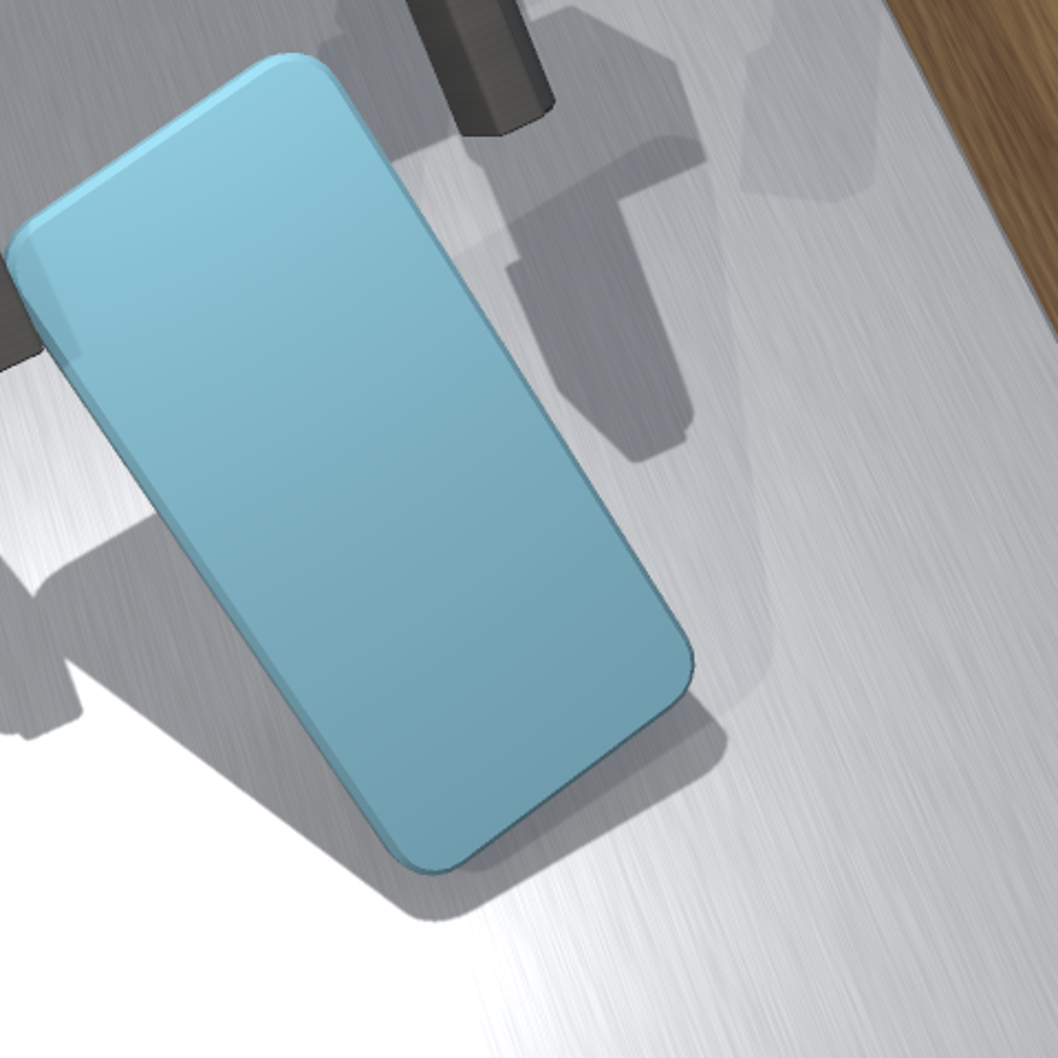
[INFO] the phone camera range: 0.54 m
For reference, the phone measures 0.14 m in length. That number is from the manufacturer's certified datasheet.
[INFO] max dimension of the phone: 0.14 m
